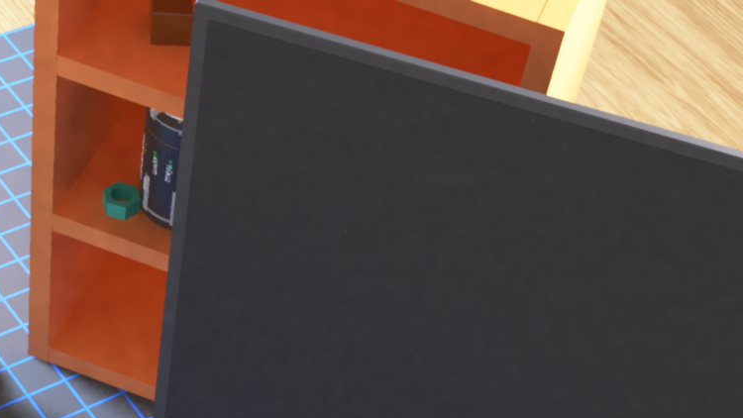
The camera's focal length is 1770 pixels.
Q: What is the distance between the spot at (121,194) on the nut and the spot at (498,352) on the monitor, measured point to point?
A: 36 cm.
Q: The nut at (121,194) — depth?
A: 136 cm.
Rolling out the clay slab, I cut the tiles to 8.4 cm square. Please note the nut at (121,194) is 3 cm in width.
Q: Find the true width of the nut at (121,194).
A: 3 cm.
